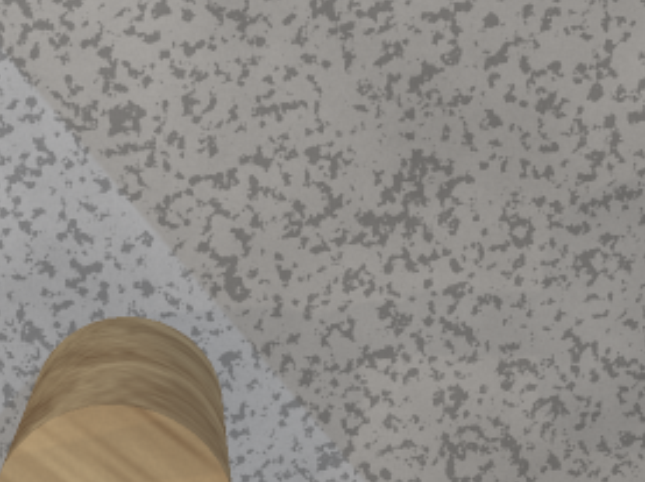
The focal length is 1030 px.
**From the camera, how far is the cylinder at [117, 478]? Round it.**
About 17 cm

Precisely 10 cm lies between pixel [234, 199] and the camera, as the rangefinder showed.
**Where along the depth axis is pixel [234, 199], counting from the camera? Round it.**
10 cm

